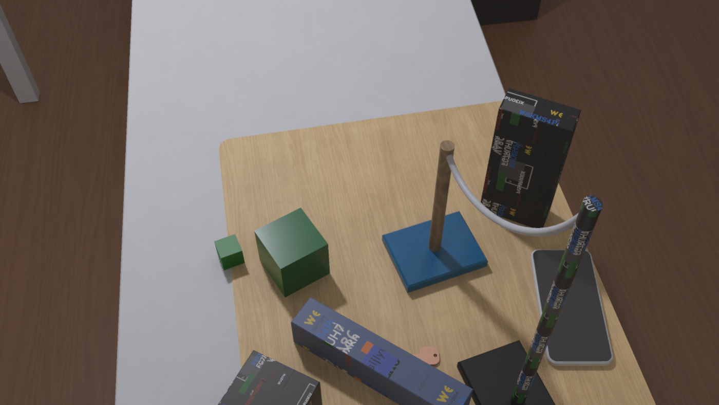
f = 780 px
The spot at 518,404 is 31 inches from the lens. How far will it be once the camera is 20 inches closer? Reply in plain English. It works out to 11 inches.
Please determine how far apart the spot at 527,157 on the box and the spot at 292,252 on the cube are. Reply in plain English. The direct distance between the spot at 527,157 on the box and the spot at 292,252 on the cube works out to 11 inches.
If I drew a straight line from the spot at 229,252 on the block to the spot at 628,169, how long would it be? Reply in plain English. The segment joining the spot at 229,252 on the block and the spot at 628,169 has a length of 57 inches.
